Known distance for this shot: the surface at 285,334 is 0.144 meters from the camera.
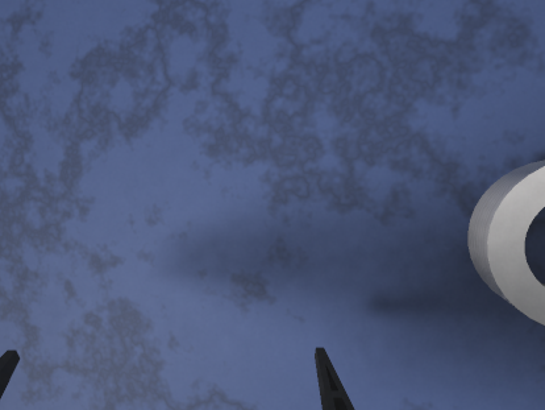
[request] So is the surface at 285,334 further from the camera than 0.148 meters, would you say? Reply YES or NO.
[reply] NO
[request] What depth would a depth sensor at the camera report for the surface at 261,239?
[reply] approximately 0.144 meters
